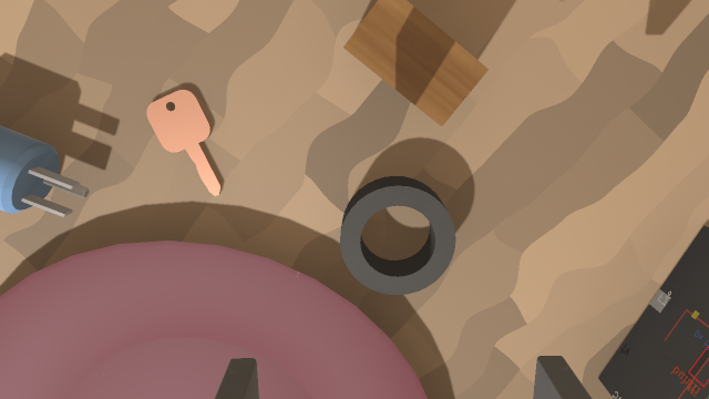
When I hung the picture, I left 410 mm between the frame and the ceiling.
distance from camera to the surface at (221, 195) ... 232 mm
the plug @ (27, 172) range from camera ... 203 mm
